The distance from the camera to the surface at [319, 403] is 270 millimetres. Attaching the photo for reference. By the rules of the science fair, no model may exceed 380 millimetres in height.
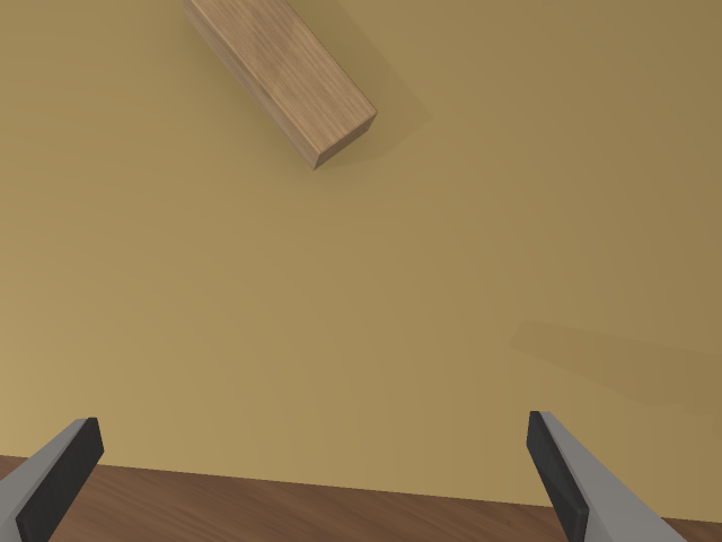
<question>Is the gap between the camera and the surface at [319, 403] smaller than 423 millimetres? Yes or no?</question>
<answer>yes</answer>
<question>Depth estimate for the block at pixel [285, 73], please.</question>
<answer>271 millimetres</answer>
